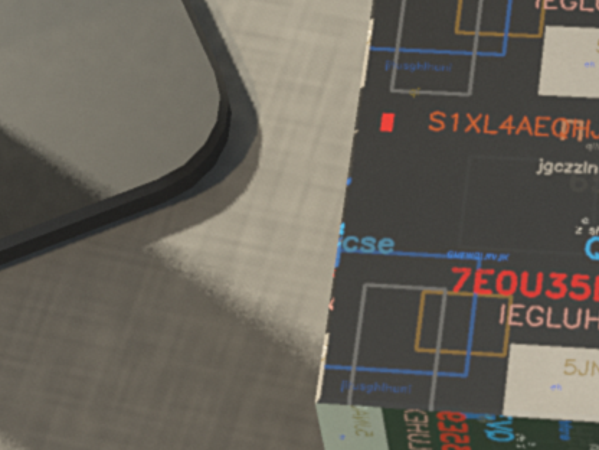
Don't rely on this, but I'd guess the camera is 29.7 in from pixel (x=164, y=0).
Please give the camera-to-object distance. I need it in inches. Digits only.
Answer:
34.1
